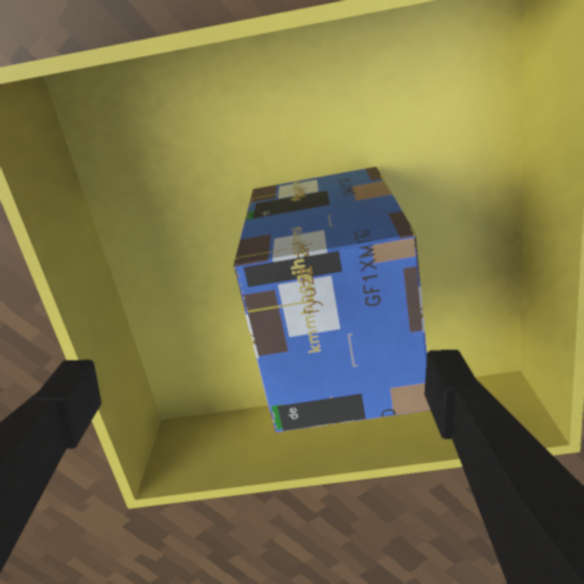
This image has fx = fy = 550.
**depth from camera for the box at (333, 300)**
16.3 cm

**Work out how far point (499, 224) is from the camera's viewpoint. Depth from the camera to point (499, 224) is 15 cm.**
15 cm

